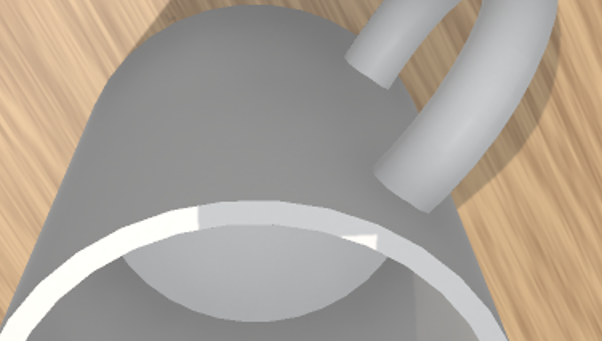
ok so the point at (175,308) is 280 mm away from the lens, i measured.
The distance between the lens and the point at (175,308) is 280 mm.
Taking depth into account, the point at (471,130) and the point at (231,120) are 40 mm apart.
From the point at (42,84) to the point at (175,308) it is 62 mm.
